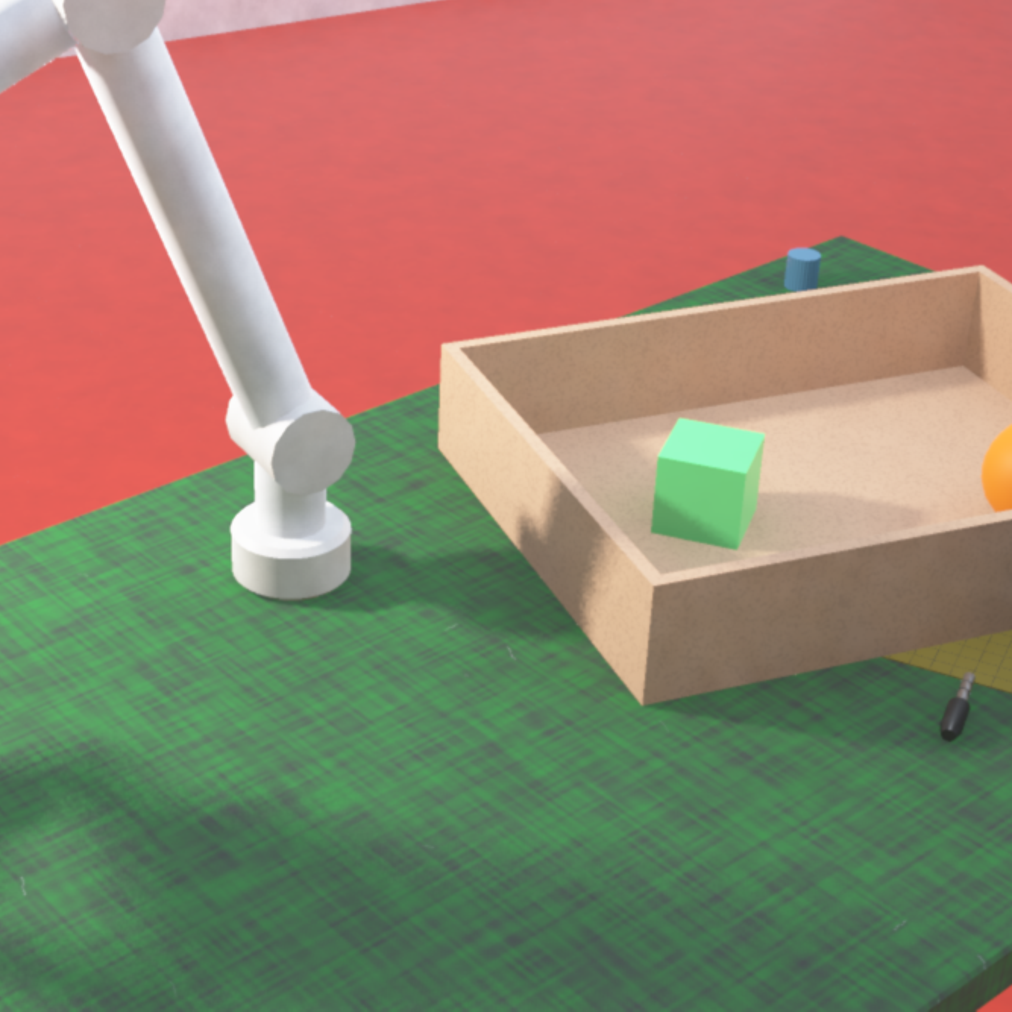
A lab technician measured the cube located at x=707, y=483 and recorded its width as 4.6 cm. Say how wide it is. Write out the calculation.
True span ≈ 4.6 cm (your figure)
So the width is 4.6 cm.
